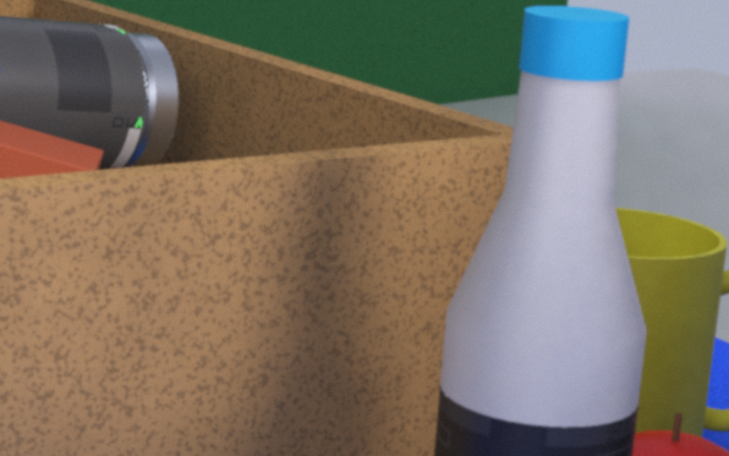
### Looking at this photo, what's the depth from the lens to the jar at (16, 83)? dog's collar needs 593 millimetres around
732 millimetres

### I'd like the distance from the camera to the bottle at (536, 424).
539 millimetres

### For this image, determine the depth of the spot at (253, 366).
614 millimetres

